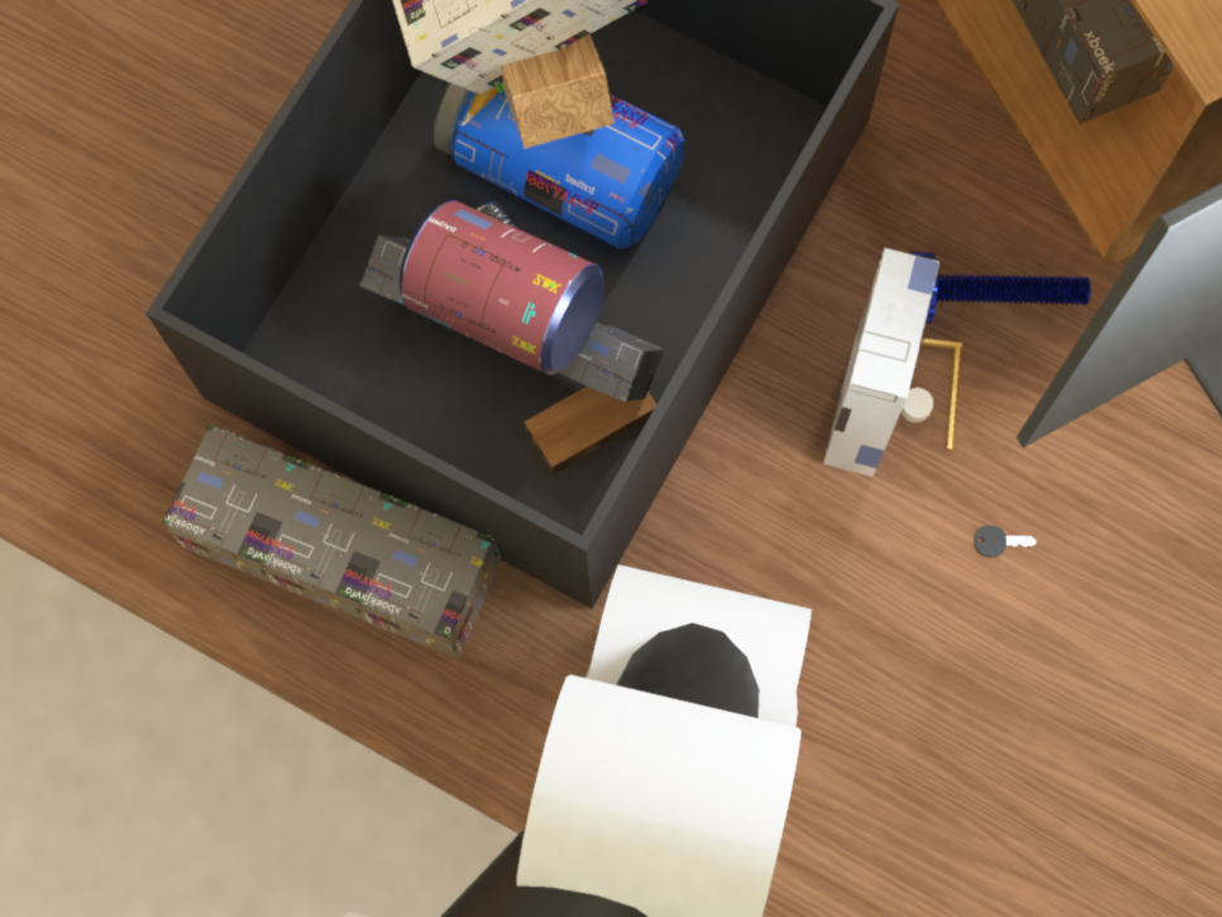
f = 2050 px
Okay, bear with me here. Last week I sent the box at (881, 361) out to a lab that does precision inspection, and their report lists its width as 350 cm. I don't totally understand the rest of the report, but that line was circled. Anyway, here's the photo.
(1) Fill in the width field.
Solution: It looks closer to 4 cm, so I'd double-check that 350 cm.
